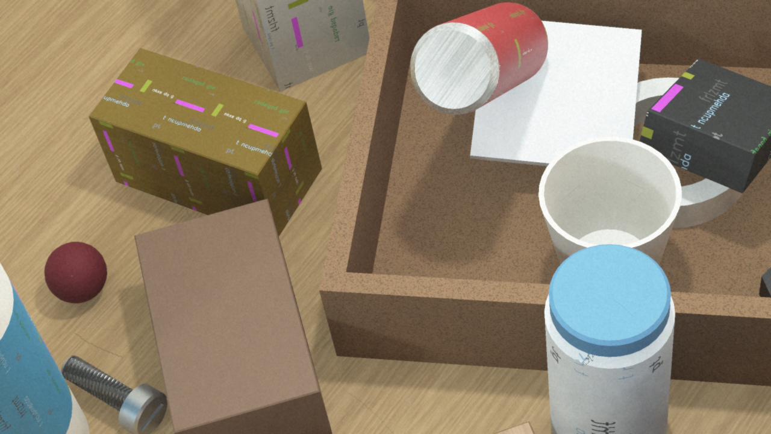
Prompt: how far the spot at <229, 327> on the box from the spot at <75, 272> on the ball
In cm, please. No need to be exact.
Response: 12 cm

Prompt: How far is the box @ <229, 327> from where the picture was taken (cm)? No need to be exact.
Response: 93 cm

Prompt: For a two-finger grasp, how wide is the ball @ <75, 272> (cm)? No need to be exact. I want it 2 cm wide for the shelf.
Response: 4 cm

